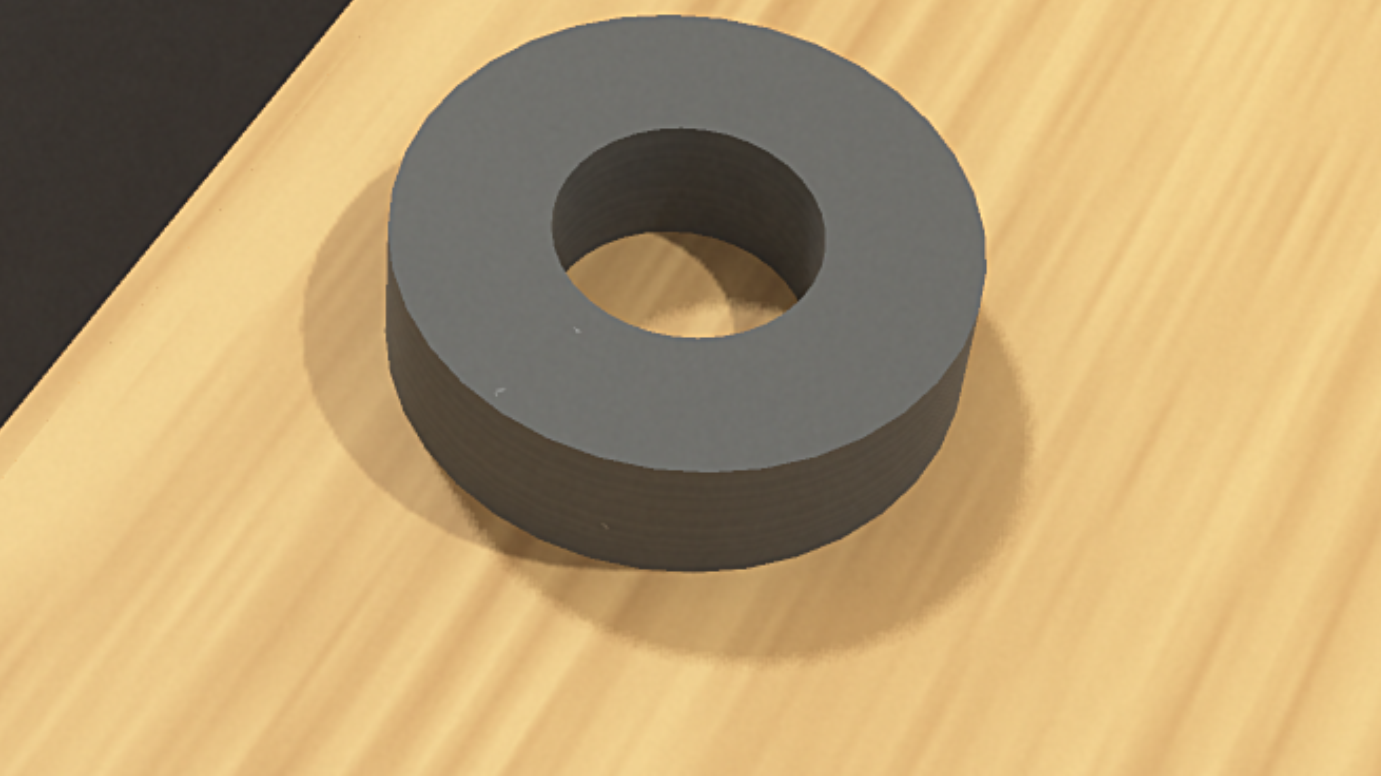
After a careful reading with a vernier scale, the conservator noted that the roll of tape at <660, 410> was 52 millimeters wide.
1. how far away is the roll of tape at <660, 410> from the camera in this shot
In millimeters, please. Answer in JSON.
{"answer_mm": 291}
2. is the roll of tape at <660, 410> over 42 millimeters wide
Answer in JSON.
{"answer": true}
